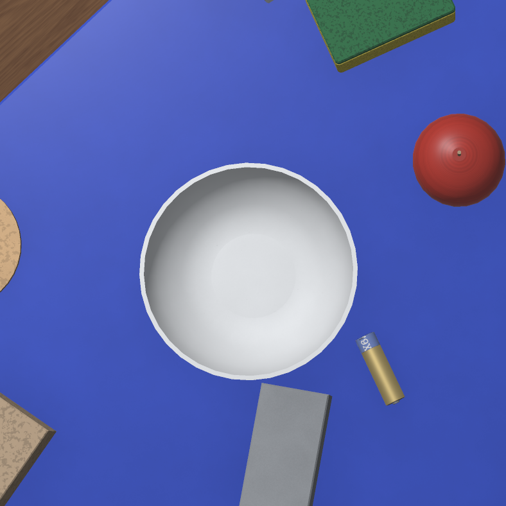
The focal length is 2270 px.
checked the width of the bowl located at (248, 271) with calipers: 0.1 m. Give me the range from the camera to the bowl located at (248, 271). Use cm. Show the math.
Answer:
Actual size = 10.0 cm (from the question)
Edge pixels: (150, 320), (345, 222)
Size in pixels = sqrt((345 - 150)^2 + (320 - 222)^2) = 218 px
Distance from the camera = focal length * actual size / size in pixels = 2270 * 10.0 / 218 = 104.1 cm
